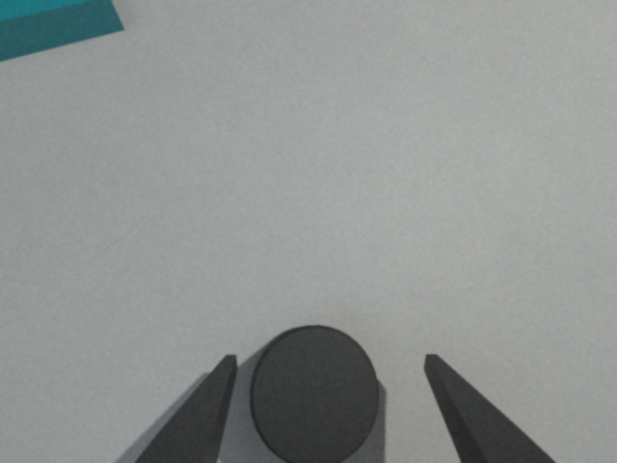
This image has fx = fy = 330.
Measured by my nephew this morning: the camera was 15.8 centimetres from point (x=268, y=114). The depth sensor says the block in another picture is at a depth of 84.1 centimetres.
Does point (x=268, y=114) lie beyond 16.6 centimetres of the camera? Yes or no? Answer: No.
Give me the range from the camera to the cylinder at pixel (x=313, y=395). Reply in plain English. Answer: In camera coordinates, the cylinder at pixel (x=313, y=395) has a depth of 9.9 centimetres.
